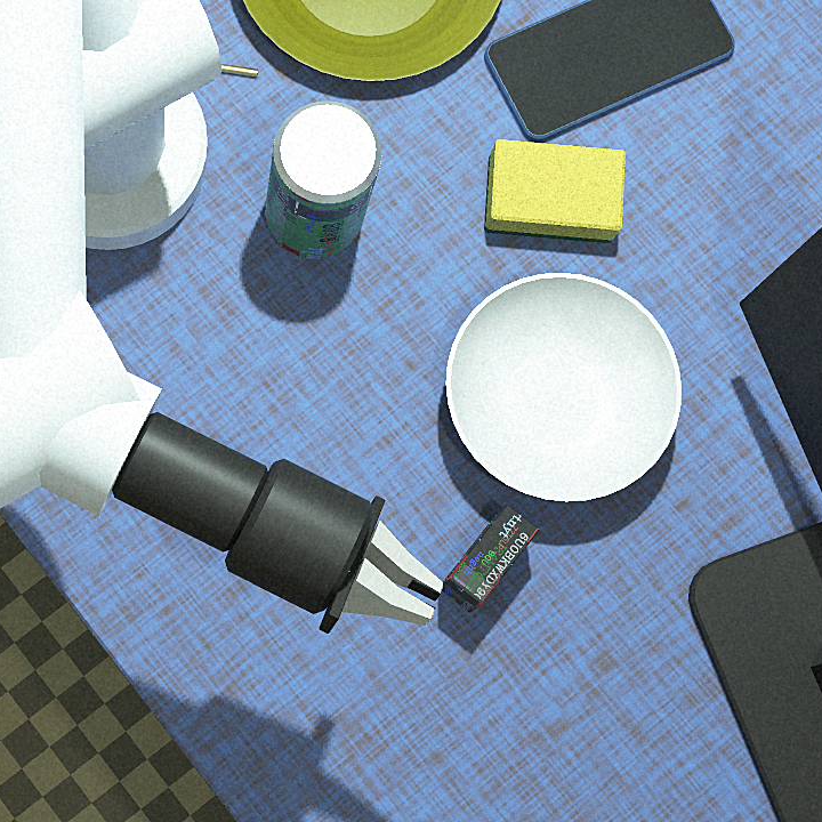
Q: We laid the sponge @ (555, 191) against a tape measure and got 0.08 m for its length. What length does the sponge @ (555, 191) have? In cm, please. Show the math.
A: Physical size ≈ 8.0 cm (your figure)
There's nothing to calculate: the length is 8.0 cm.
